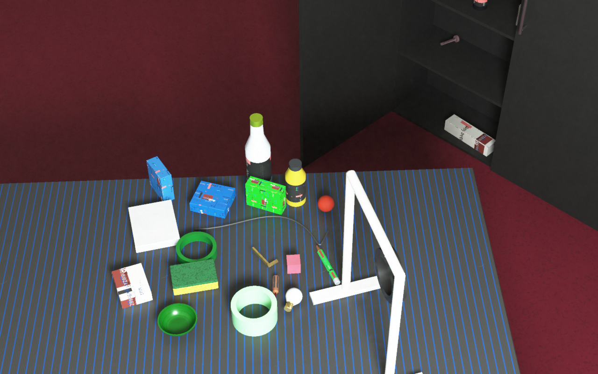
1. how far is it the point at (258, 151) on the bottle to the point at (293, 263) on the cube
28 centimetres
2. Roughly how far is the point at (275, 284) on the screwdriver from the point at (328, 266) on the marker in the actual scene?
13 centimetres
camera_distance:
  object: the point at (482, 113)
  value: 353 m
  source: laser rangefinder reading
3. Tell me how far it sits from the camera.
Roughly 353 centimetres. The 353 m figure must have the wrong number or unit.
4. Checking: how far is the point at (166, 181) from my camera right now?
234 centimetres
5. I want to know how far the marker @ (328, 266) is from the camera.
223 centimetres
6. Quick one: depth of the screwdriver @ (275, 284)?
220 centimetres
